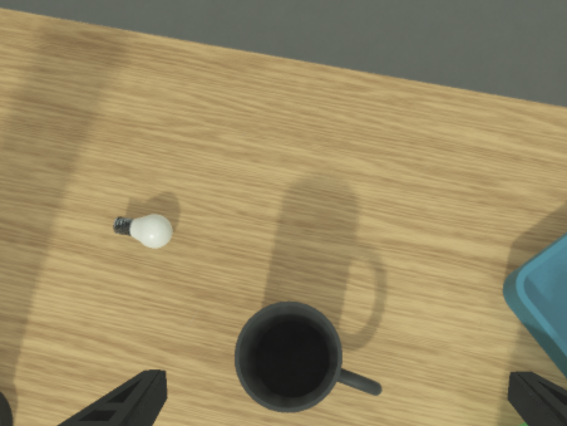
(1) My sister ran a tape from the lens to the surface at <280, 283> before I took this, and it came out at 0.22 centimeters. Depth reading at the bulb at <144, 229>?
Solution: 41.2 centimeters
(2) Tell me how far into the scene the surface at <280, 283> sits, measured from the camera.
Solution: 0.22 centimeters can't be right. It looks like about 42.1 centimeters.
